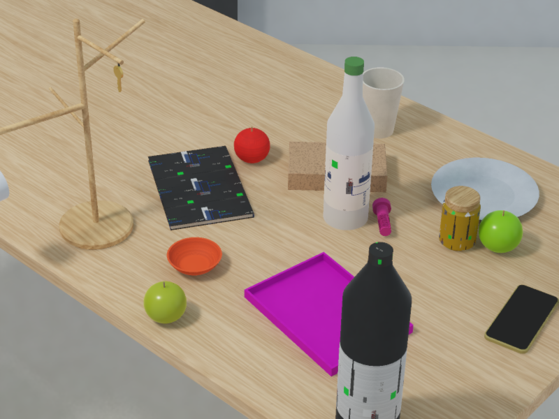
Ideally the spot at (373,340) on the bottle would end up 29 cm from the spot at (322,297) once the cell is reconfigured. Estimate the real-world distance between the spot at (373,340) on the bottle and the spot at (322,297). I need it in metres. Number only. 0.37
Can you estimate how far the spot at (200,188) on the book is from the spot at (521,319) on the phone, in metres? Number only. 0.6
